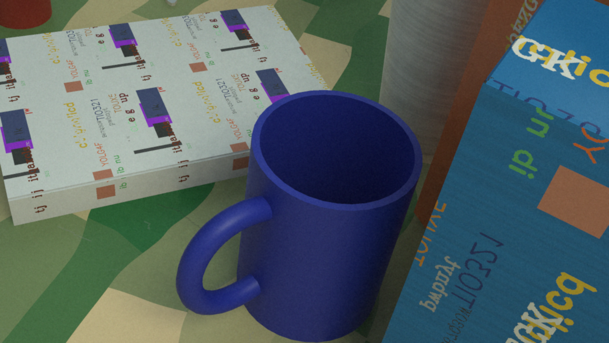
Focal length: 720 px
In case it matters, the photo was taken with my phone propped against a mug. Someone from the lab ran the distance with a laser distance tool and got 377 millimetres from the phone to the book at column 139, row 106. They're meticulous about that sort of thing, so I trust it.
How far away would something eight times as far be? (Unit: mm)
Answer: 3016 millimetres
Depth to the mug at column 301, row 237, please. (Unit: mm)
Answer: 265 millimetres
